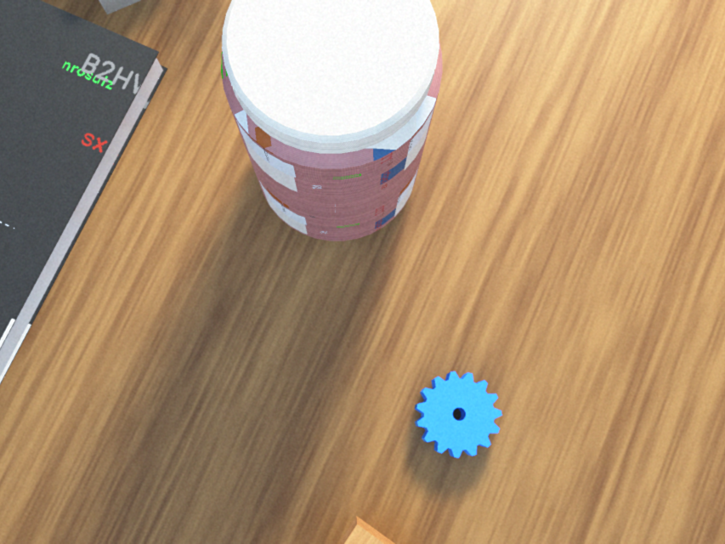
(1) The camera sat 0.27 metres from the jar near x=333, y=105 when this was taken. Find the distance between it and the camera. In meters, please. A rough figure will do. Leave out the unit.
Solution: 0.27
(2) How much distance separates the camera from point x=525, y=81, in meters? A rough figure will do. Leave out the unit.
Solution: 0.42
